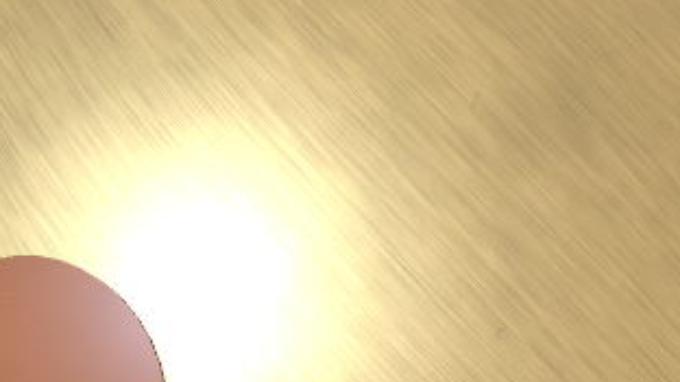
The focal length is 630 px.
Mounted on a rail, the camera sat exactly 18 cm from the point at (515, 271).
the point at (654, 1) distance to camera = 21.7 cm
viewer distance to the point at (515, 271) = 18 cm
